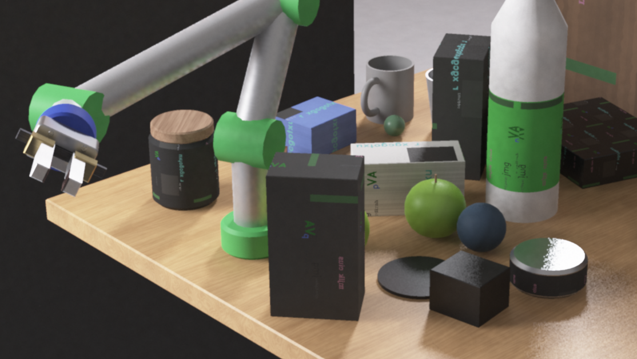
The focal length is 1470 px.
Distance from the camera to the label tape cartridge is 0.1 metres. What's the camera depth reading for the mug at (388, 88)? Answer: About 2 metres.
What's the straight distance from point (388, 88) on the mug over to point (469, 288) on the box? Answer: About 0.6 metres.
